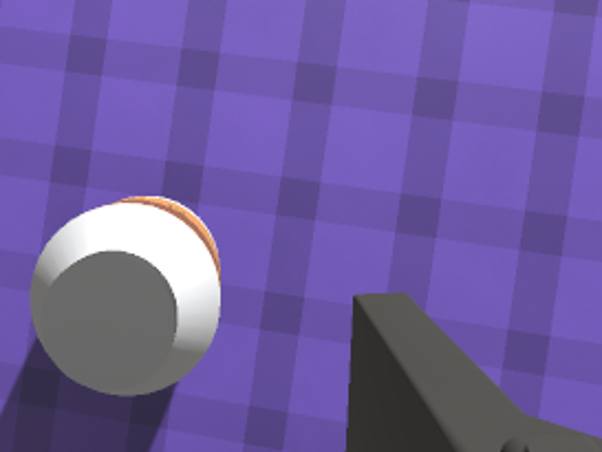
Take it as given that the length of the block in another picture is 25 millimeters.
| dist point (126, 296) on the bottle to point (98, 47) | 147 millimeters |
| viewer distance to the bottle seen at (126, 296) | 222 millimeters |
